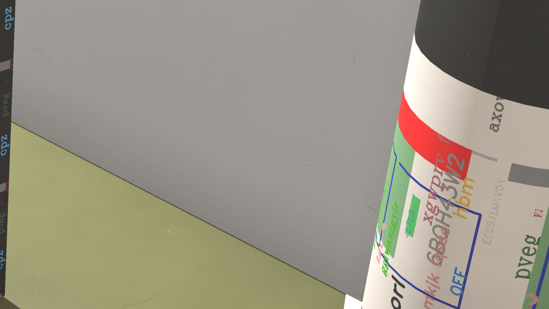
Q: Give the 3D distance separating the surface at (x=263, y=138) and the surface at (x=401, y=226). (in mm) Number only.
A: 135
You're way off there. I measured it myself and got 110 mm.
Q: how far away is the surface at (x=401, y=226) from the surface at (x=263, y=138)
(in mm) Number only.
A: 110
